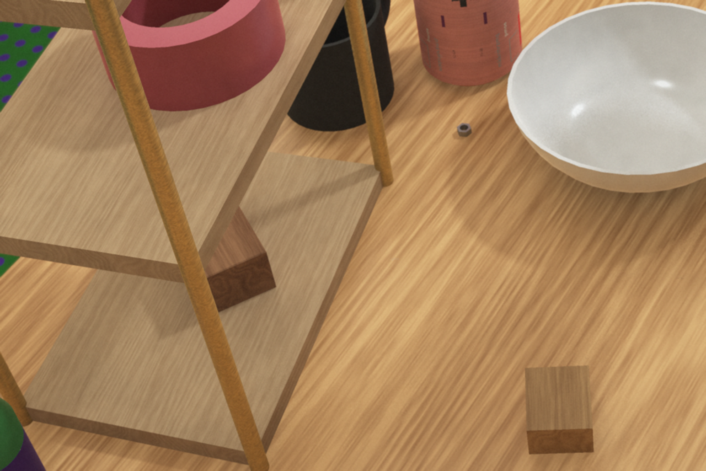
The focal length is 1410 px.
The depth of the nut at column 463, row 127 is 105.4 centimeters.
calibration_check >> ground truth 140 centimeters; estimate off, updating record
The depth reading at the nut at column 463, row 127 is 140 centimeters.
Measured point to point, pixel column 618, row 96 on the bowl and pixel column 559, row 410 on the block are 40.3 centimeters apart.
